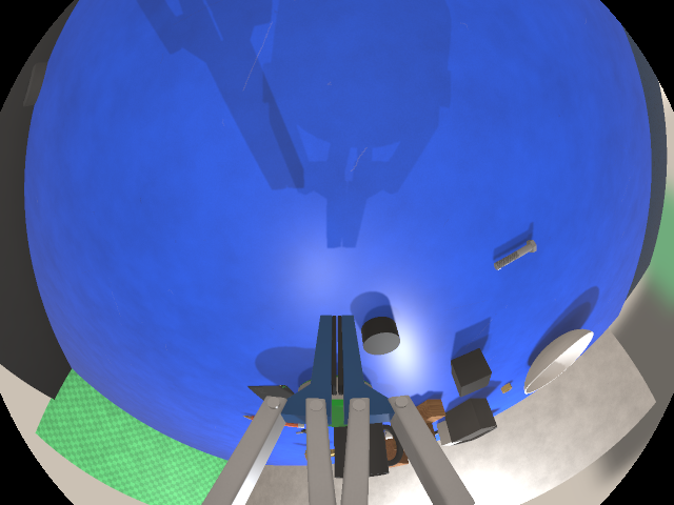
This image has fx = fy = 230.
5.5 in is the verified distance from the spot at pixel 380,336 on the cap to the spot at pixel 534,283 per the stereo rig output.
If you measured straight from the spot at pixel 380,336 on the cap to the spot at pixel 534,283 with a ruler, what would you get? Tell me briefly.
It comes to 5.5 in.

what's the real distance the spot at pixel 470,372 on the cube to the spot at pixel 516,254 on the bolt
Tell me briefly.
I get 4.5 in.

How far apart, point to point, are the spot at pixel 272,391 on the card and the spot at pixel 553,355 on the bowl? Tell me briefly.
13.2 in

